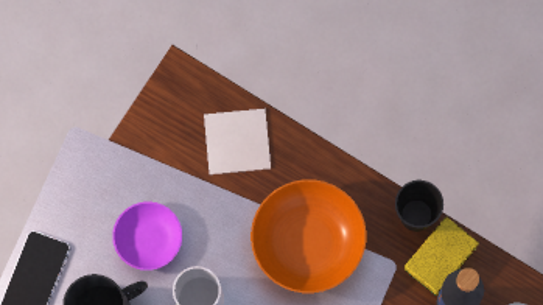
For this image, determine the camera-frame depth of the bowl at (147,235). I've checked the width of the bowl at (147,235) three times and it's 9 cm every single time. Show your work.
Physical size = 9.0 cm, as given
Edges: (123, 260), (171, 211)
Size in pixels = √((171 − 123)² + (260 − 211)²) = 69 px
Focal length ≈ 1780 px
Distance from the camera = focal length × physical size / size in pixels = 1780 × 9.0 / 69 = 232.2 cm
